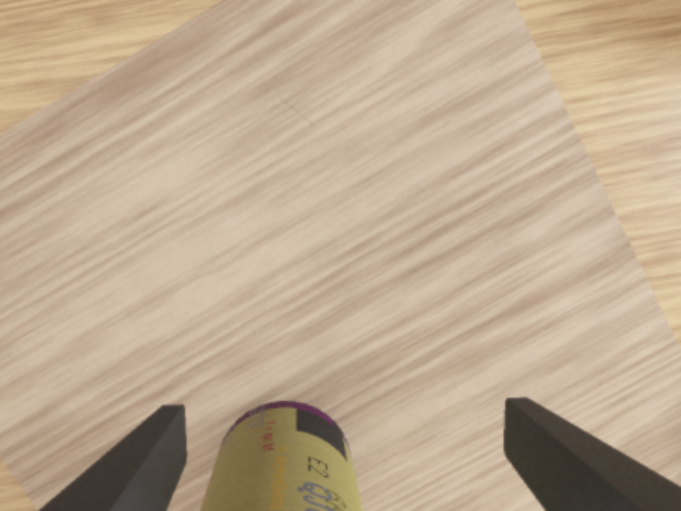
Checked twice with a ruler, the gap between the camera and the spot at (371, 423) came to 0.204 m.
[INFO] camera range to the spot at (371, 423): 0.204 m.
